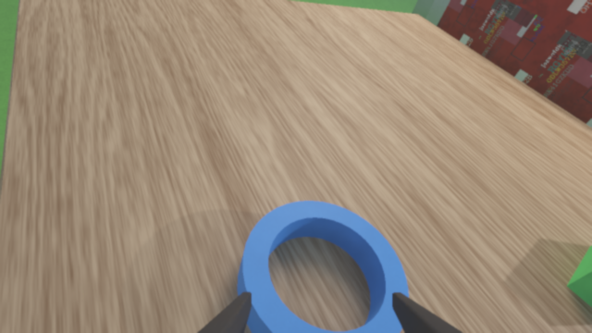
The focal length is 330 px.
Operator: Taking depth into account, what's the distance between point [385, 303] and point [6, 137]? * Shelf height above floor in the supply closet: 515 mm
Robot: The straight-line distance between point [385, 303] and point [6, 137] is 291 mm.
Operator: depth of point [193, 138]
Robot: The depth at point [193, 138] is 292 mm.
